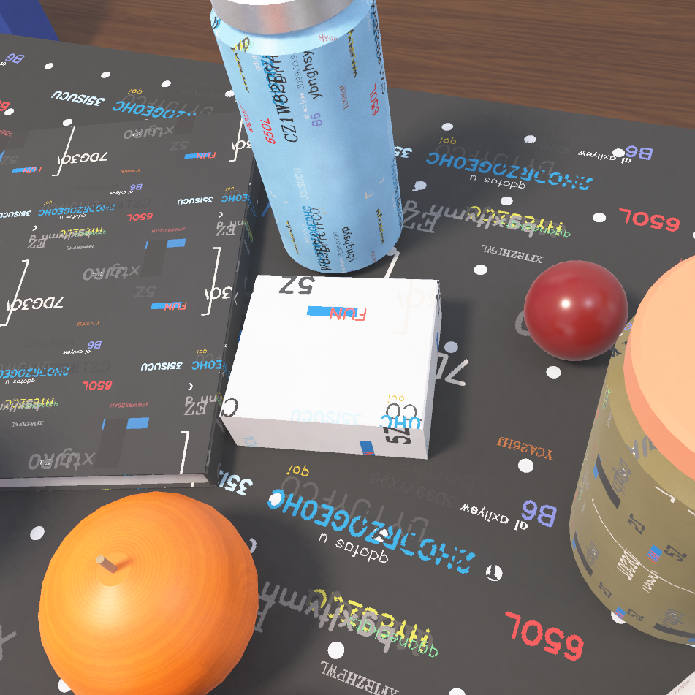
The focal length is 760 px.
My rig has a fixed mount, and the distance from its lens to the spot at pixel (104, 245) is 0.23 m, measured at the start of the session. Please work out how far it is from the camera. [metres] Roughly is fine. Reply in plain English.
The range from the camera to the spot at pixel (104, 245) is 0.23 m.
